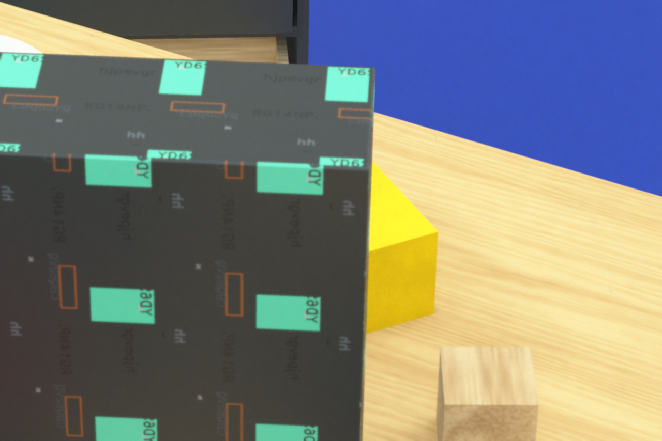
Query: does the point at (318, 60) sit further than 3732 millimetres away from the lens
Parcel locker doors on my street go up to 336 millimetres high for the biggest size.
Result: No.
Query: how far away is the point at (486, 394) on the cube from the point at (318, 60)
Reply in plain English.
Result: The point at (486, 394) on the cube and the point at (318, 60) are 1802 millimetres apart.
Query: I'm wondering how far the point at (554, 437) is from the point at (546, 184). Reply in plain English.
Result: Going straight from the point at (546, 184) to the point at (554, 437) covers 166 millimetres.
